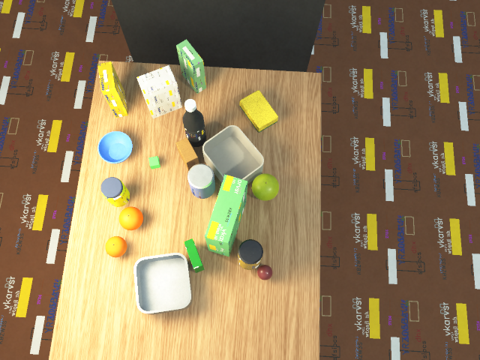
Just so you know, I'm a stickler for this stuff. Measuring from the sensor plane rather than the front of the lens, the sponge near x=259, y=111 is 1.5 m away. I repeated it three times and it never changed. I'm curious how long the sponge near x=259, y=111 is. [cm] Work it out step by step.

Distance = 150.0 cm (from the question)
Edges: (248, 96), (269, 126)
Size in the image = √((269 − 248)² + (126 − 96)²) = 37 px
Focal length ≈ 490 px
Real size = distance × size in the image ÷ focal length = 150.0 × 37 ÷ 490 = 11.3 cm
